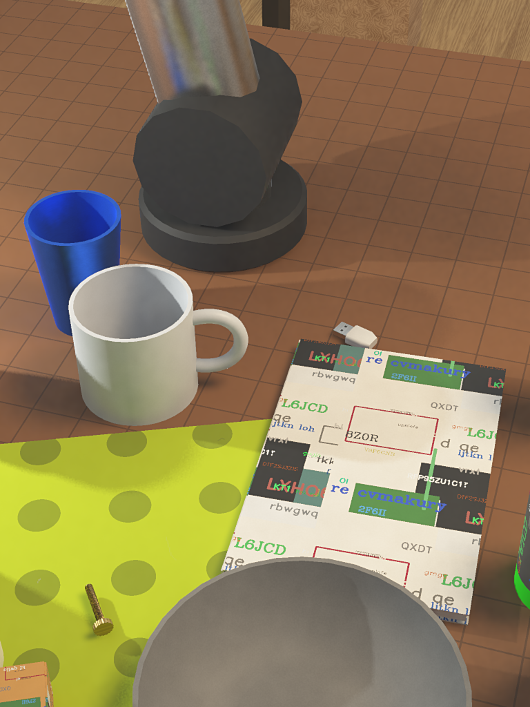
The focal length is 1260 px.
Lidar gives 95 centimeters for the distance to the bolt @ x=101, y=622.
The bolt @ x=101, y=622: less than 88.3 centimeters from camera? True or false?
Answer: False
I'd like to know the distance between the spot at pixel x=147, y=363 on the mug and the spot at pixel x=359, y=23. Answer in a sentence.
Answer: The distance from the spot at pixel x=147, y=363 on the mug to the spot at pixel x=359, y=23 is 249.9 centimeters.
